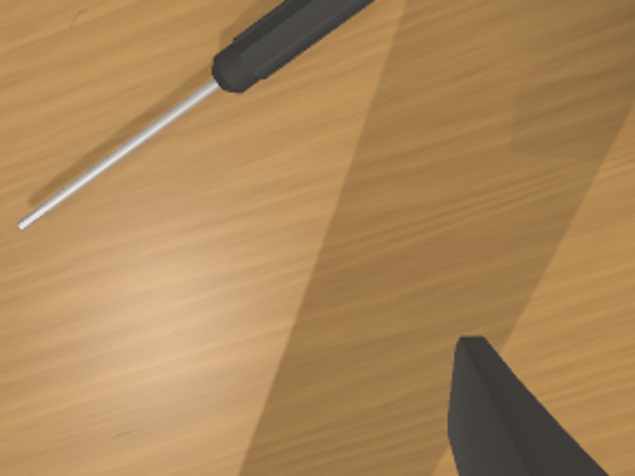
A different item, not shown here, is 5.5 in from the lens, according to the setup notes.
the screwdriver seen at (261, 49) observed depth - 7.5 in
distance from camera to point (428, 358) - 9.8 in
